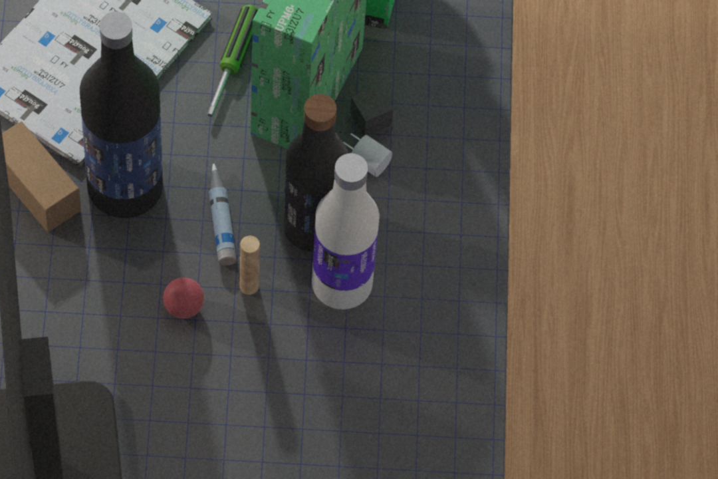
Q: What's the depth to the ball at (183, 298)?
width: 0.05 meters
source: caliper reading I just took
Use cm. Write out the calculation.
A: Actual size ≈ 5.0 cm (as stated)
Edges: (163, 298), (203, 298)
Size in pixels = 203 - 163 = 40 px
Focal length ≈ 2970 px
Distance = focal length × actual size / size in pixels = 2970 × 5.0 / 40 = 371.2 cm
